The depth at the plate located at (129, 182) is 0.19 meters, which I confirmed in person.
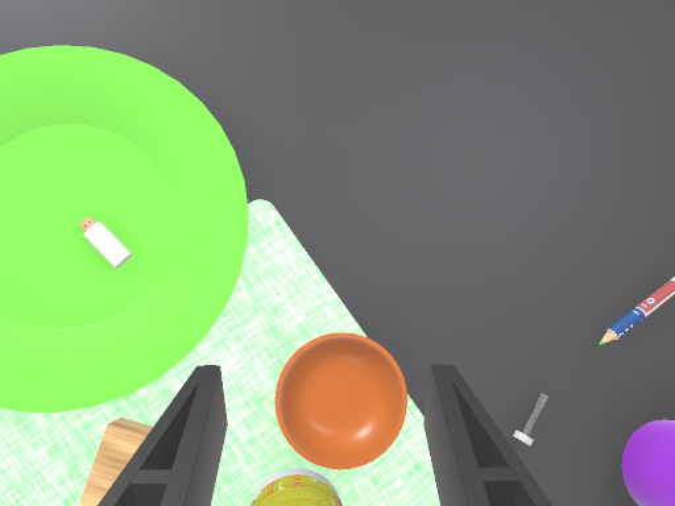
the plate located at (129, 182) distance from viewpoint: 0.19 meters
